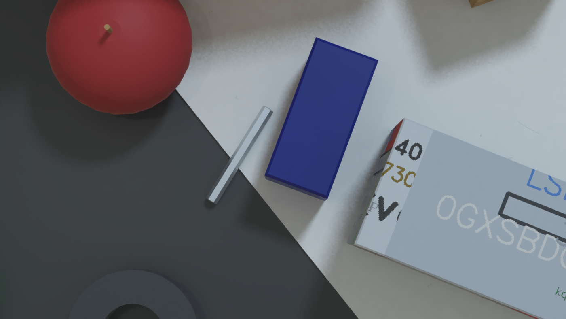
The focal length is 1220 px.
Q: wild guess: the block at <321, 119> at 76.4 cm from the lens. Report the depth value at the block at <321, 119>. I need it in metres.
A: 0.577 m.
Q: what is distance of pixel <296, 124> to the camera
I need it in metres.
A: 0.577 m.
